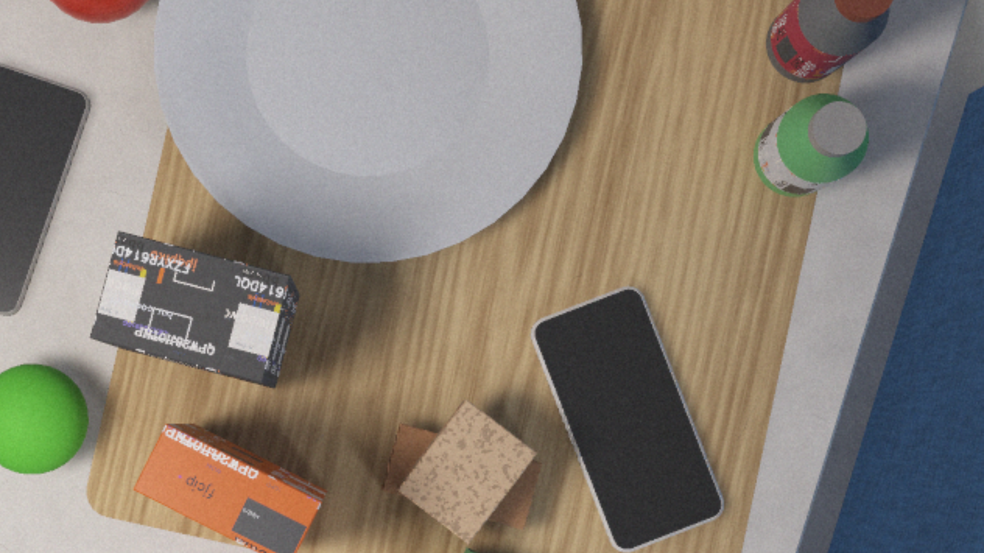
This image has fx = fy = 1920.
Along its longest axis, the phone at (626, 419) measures 0.152 m.
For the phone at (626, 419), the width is 0.073 m.
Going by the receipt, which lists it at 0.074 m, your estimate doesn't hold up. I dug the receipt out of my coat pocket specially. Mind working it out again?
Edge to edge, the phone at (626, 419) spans 0.074 m.
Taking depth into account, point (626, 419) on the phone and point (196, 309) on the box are 0.303 m apart.
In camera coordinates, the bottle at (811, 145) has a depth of 1.116 m.
